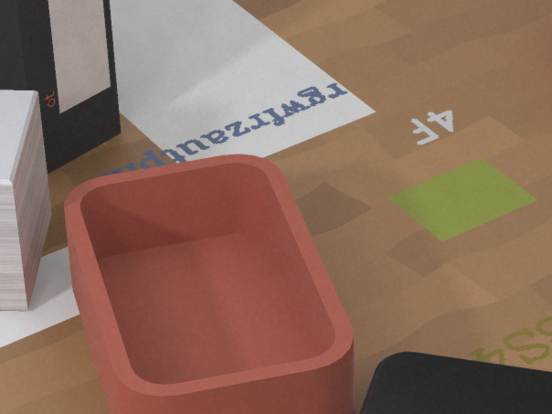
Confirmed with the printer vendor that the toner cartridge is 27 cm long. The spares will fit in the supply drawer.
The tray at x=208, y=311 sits 71.8 cm from the camera.
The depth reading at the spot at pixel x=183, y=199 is 73.6 cm.
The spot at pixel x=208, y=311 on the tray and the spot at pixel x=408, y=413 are 8 cm apart.
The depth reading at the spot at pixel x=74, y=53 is 76.8 cm.
